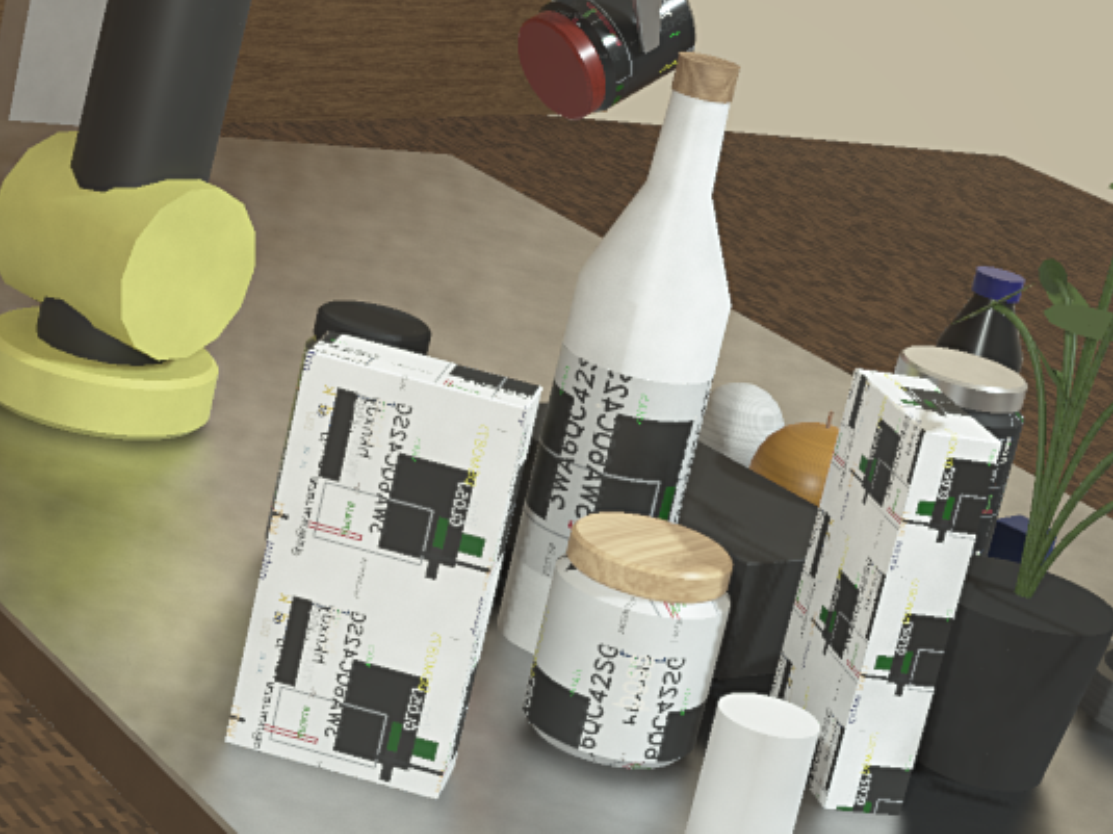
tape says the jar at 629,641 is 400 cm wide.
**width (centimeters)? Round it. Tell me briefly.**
That 400 cm doesn't fit this picture. I'd estimate 8 cm.

